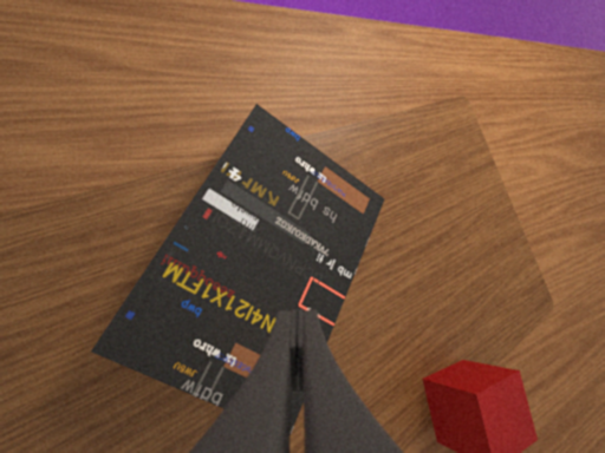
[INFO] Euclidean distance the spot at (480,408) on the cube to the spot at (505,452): 3.7 centimeters
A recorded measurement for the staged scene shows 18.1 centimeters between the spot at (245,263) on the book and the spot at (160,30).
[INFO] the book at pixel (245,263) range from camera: 20.4 centimeters
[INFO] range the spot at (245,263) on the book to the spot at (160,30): 18.1 centimeters
